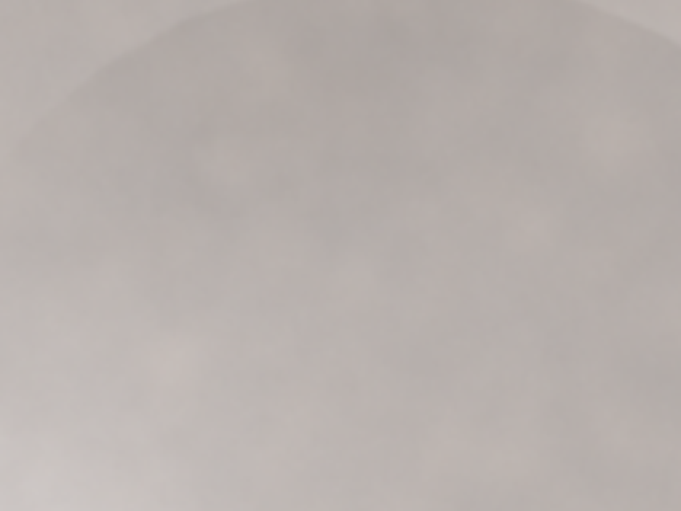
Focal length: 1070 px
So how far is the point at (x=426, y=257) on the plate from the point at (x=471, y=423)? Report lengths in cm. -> 2.8 cm
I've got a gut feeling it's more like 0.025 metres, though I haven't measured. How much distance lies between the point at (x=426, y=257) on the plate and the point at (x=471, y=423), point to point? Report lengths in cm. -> 2.8 cm
